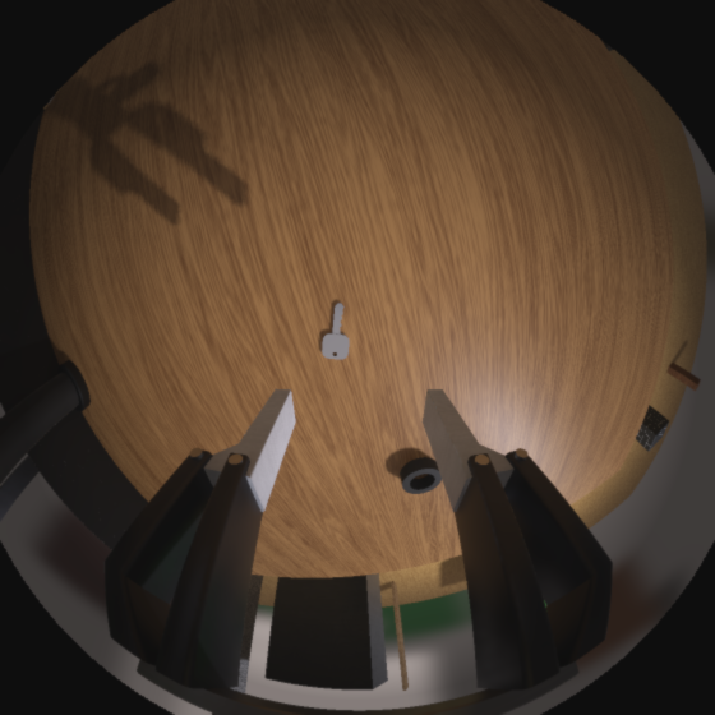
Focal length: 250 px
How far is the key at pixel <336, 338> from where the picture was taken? The key at pixel <336, 338> sits 21.4cm from the camera.
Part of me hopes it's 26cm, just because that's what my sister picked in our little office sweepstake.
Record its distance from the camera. The range from the camera to the key at pixel <336, 338> is 21.4cm.
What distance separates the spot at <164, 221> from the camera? The depth of the spot at <164, 221> is 16.5cm.
